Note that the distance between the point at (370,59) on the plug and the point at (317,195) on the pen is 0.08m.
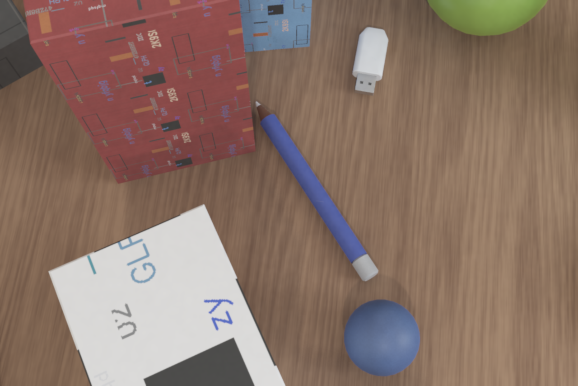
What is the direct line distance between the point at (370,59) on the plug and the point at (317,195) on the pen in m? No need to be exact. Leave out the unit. 0.08
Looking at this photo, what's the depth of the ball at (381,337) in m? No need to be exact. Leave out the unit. 0.32
